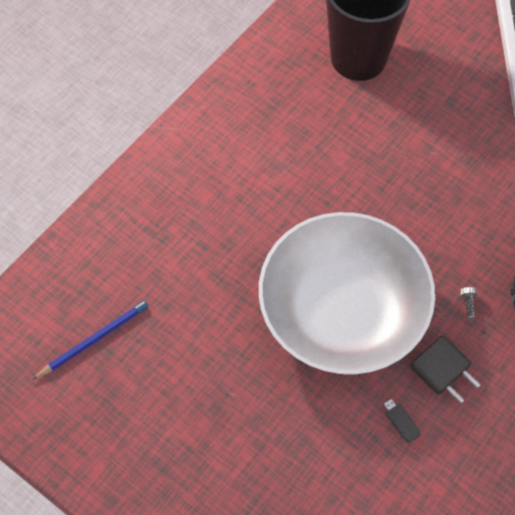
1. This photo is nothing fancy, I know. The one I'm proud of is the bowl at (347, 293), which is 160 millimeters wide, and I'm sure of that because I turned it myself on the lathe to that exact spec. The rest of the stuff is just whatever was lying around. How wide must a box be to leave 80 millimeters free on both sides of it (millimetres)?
320 millimeters.
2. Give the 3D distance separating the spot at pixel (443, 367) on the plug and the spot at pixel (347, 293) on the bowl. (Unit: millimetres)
About 116 millimeters.
